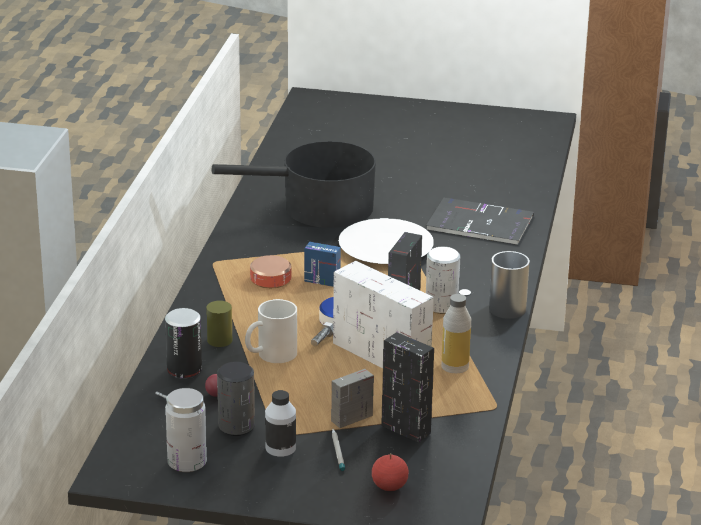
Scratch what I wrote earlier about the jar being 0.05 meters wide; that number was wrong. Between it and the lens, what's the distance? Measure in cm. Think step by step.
Actual size ≈ 6.7 cm
Edge pixels: (166, 430), (205, 429)
Size in the image = √((205 - 166)² + (430 - 429)²) = 39 px
Focal length ≈ 1930 px
Distance = focal length · actual size / size in the image = 1930 · 6.7 / 39 = 331.6 cm
